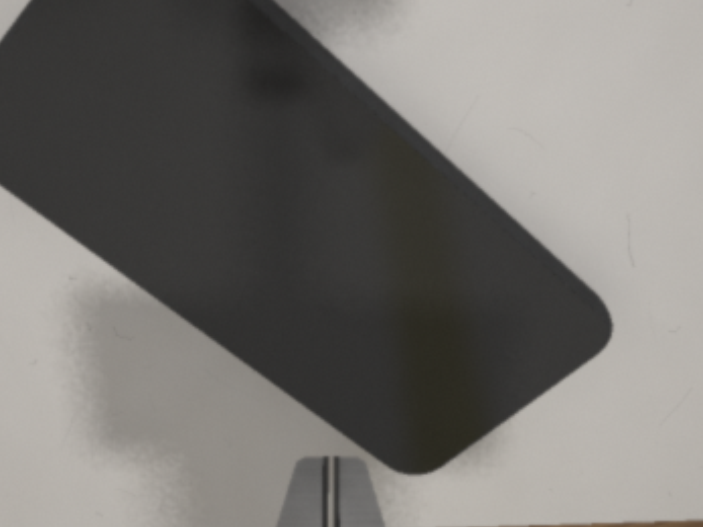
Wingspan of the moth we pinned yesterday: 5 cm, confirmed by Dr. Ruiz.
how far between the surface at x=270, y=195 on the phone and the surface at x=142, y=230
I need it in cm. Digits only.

3

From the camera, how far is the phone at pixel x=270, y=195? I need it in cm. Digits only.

18

